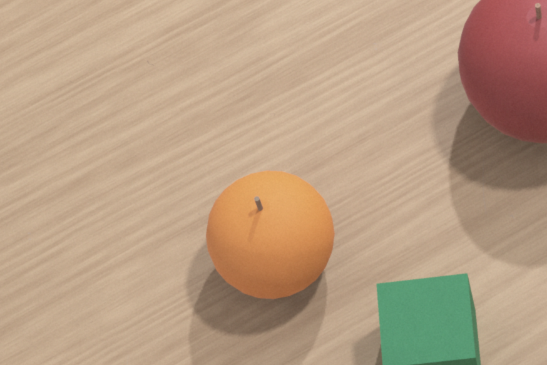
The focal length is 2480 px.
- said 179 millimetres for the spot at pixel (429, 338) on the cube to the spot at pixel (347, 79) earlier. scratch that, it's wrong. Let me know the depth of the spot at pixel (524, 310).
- 1151 millimetres
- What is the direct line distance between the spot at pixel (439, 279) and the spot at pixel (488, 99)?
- 90 millimetres
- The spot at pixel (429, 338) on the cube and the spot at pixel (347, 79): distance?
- 170 millimetres
